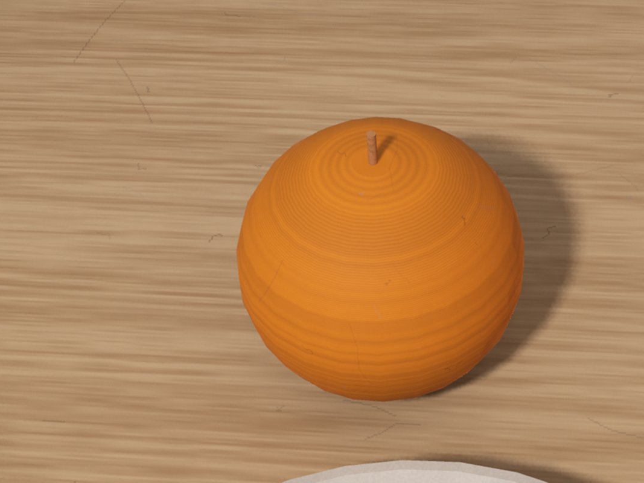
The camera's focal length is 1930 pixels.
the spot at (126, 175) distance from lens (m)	0.624
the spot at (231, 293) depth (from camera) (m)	0.584
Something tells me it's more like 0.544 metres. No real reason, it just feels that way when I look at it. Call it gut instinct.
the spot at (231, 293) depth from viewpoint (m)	0.584
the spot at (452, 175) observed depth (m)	0.513
